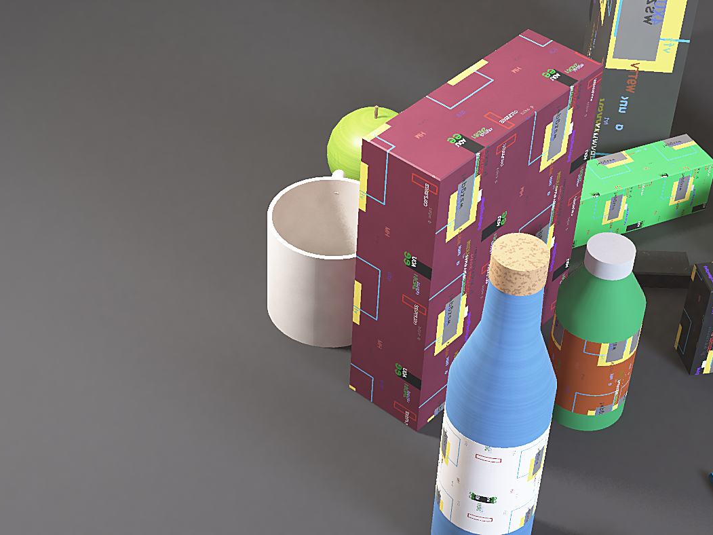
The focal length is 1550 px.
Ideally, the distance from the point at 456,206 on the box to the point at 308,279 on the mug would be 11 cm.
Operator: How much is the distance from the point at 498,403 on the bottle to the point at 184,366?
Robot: About 29 cm, straight-line.
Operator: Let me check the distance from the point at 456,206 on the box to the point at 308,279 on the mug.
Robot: About 16.1 cm, straight-line.
